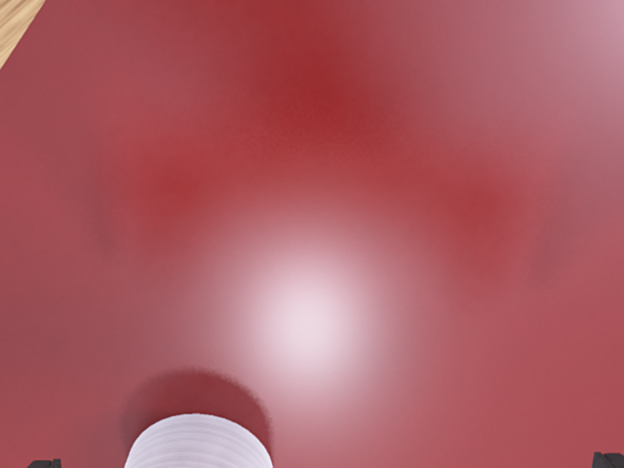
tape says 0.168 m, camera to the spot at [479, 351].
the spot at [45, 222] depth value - 0.152 m
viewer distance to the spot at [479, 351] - 0.168 m
